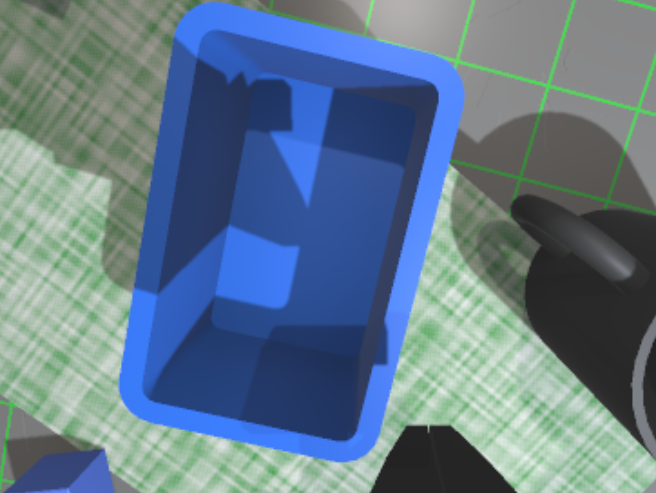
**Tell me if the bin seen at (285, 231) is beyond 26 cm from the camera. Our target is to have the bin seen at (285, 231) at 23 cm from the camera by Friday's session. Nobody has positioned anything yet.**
No

